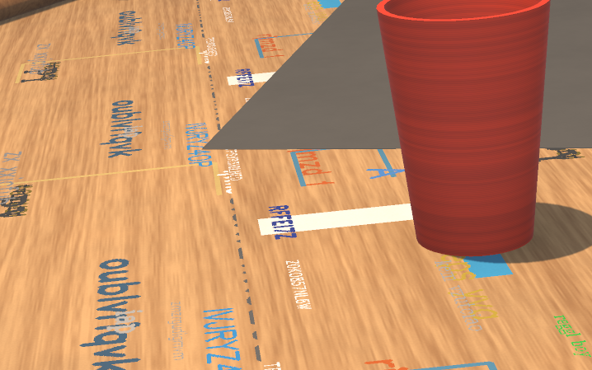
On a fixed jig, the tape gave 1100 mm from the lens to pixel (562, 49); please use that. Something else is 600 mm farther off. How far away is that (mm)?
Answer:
1700
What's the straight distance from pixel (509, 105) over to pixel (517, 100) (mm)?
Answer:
5
